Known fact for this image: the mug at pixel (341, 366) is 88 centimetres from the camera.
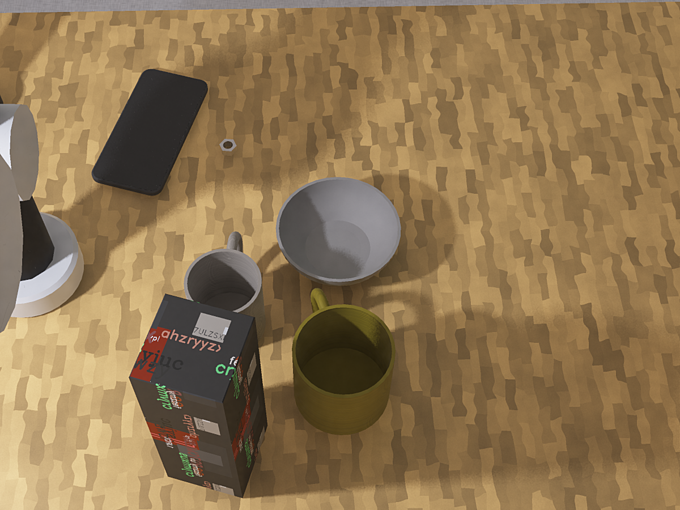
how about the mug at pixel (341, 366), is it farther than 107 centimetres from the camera No
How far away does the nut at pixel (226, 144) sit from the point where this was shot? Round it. Approx. 101 centimetres
